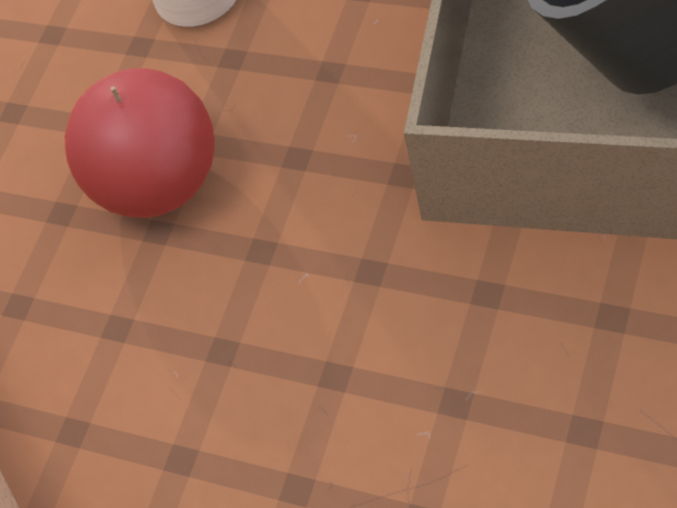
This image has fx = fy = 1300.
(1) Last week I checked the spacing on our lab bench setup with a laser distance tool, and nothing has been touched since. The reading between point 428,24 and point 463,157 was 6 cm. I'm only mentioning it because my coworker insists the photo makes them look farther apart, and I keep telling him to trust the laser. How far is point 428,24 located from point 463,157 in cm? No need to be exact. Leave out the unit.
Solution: 6
